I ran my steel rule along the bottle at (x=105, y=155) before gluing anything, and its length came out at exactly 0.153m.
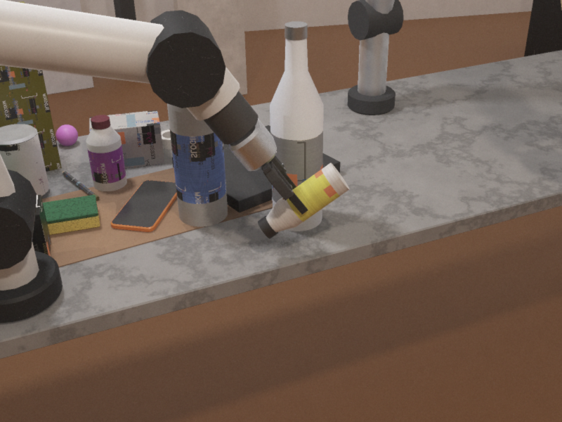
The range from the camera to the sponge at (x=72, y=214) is 1.285m.
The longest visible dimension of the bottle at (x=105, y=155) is 0.153m.
